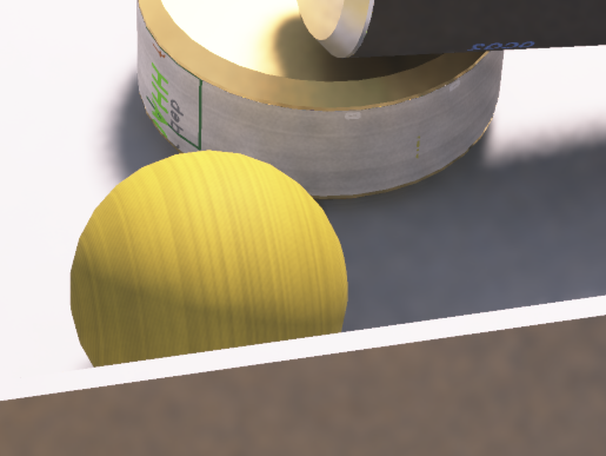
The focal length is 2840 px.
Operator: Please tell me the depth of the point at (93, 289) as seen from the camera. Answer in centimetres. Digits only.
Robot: 56.2
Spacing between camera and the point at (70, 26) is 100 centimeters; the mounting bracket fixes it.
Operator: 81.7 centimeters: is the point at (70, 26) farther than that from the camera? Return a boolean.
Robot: true
